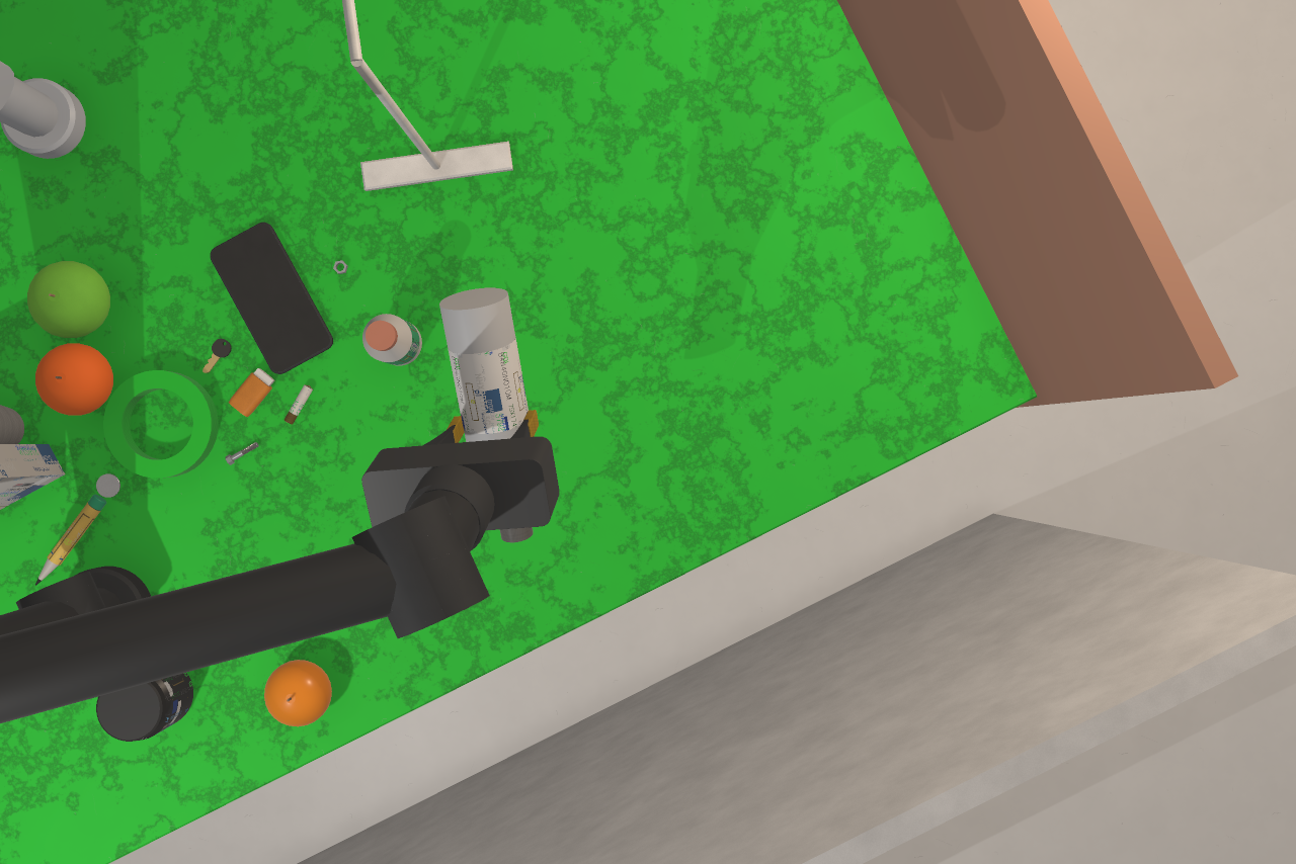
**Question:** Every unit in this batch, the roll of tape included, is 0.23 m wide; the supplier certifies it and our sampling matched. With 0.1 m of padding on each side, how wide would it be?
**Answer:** 0.43 m

